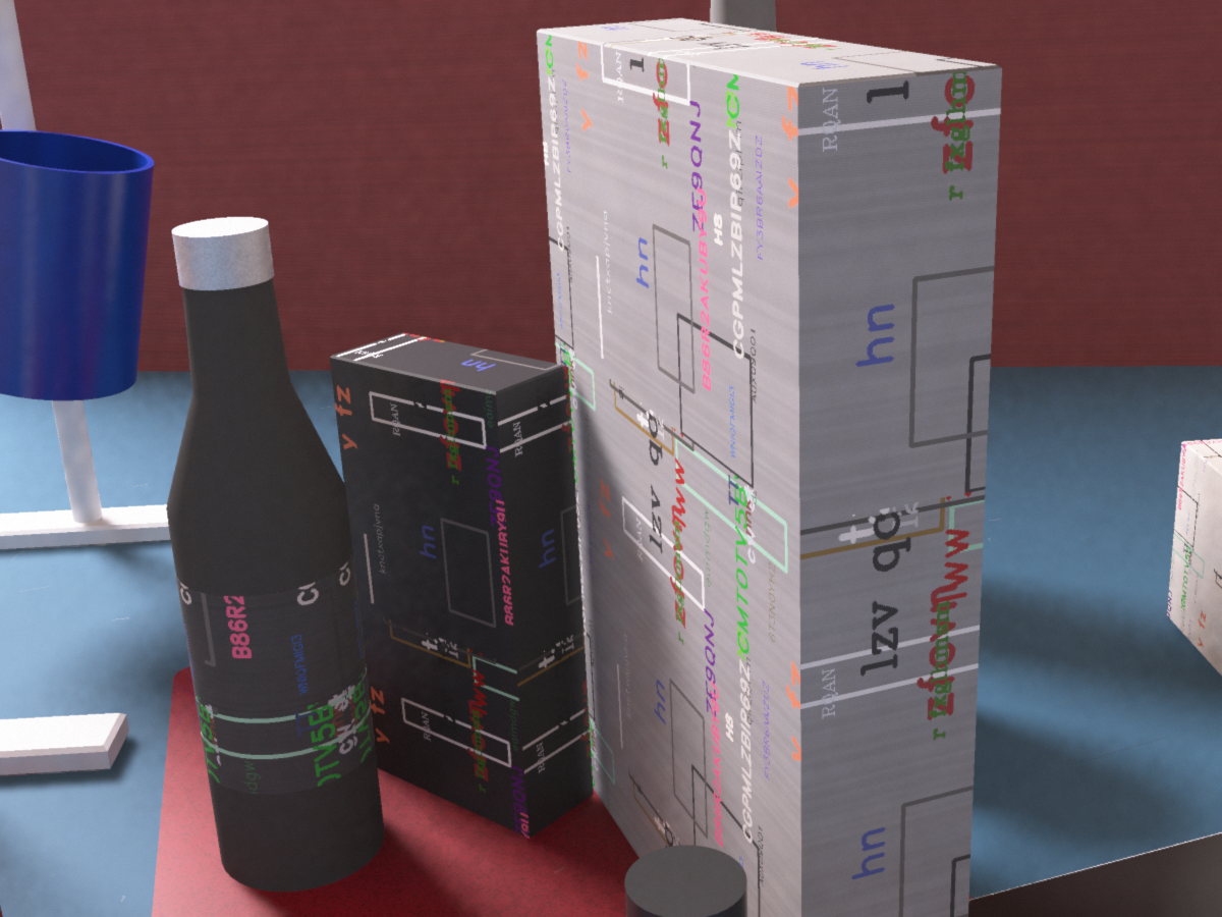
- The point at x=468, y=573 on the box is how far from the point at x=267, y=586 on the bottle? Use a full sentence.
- The distance from the point at x=267, y=586 on the bottle to the point at x=468, y=573 on the box is 7.4cm.
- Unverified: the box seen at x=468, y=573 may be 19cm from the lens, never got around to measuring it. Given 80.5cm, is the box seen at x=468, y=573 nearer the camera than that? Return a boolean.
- true
